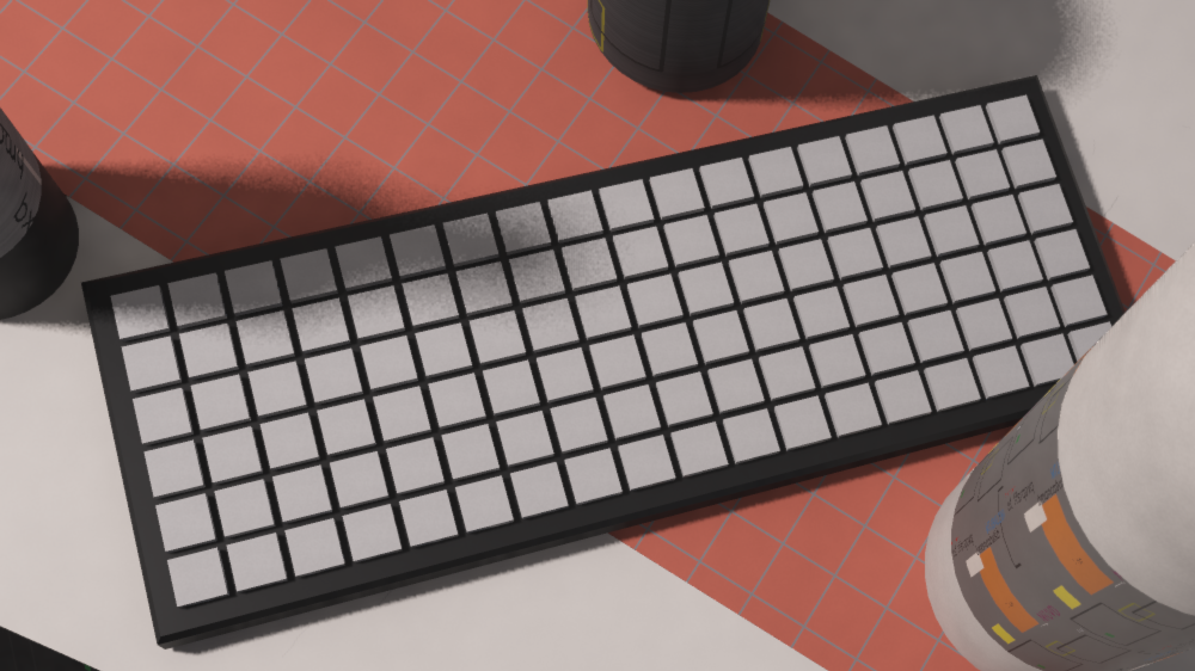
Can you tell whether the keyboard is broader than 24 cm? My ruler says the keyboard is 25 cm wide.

Yes.

